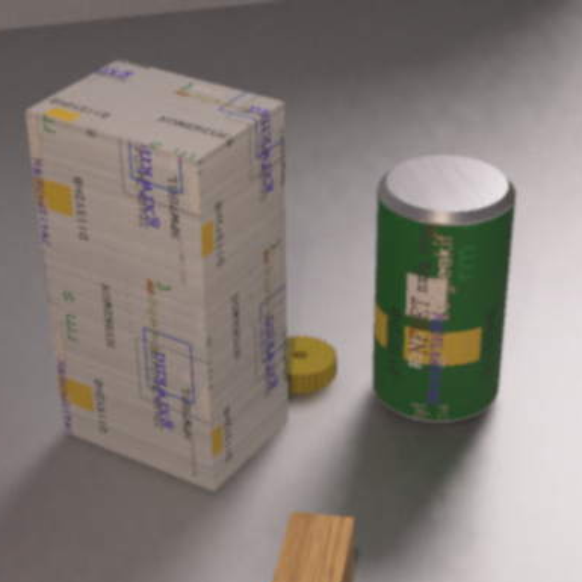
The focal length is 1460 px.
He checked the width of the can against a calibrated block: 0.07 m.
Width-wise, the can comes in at 0.07 m.
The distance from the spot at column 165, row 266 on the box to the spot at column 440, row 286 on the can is 0.15 m.
